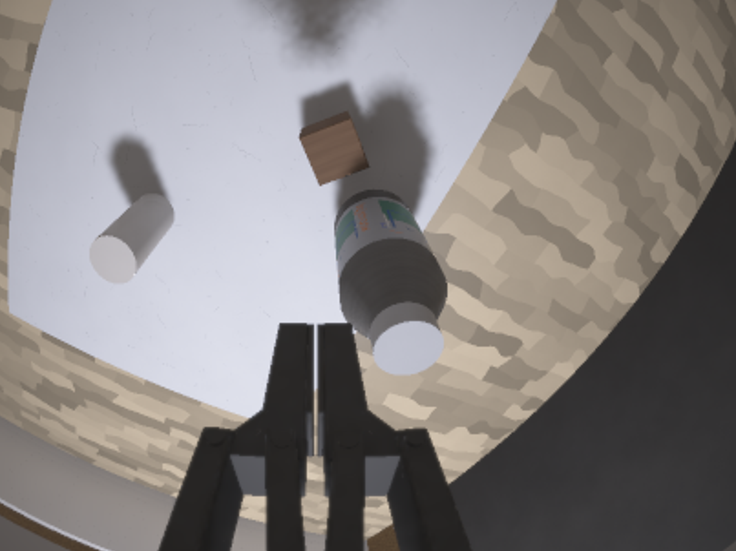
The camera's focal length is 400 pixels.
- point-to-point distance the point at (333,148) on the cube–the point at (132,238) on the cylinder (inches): 4.8
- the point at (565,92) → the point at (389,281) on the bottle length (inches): 7.4
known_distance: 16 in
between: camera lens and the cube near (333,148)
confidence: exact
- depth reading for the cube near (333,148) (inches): 16
